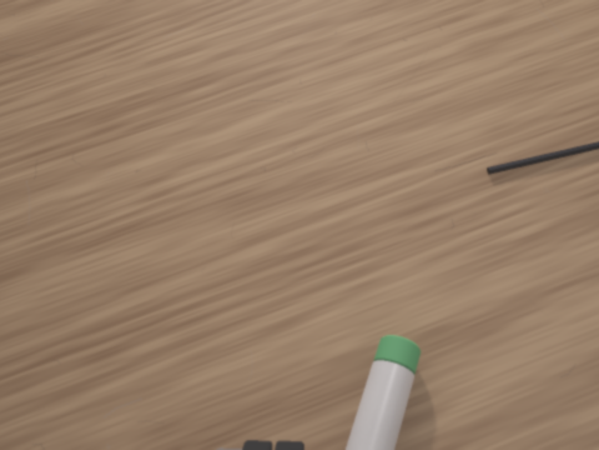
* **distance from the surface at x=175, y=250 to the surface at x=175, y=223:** 1.6 cm
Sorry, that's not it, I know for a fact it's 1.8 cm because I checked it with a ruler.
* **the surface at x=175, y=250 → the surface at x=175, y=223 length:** 1.8 cm
